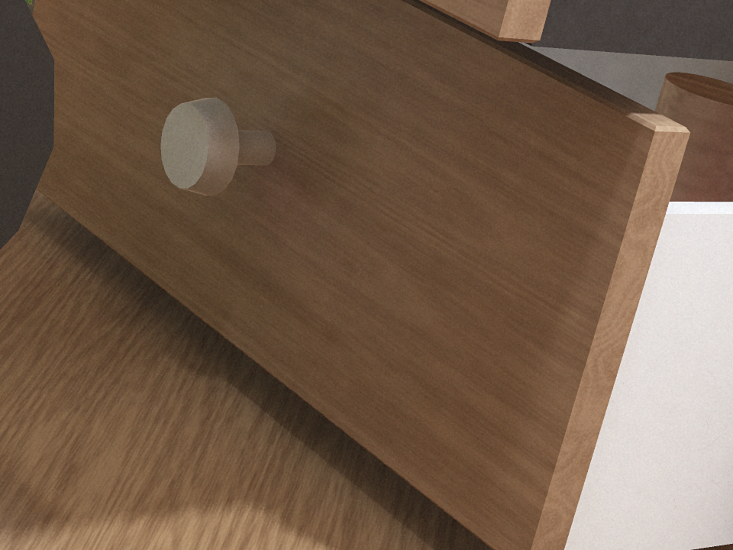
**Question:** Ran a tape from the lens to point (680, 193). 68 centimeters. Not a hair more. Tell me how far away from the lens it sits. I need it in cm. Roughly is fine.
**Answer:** 68 centimeters

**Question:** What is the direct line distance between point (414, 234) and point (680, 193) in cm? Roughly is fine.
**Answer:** Approximately 16 centimeters

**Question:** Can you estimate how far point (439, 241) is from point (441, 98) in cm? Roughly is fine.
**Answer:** Approximately 4 centimeters

